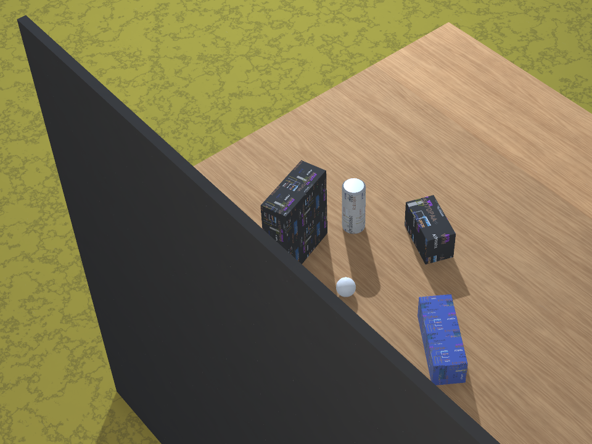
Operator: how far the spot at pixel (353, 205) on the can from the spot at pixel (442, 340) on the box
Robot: 39cm
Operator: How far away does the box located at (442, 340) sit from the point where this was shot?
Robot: 223cm
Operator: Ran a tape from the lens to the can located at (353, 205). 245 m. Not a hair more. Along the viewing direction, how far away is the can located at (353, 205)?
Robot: It looks closer to 245cm, so I'd double-check that 245 m.
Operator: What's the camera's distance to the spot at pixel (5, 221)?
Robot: 350cm
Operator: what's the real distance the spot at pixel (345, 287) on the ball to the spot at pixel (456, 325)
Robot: 26cm
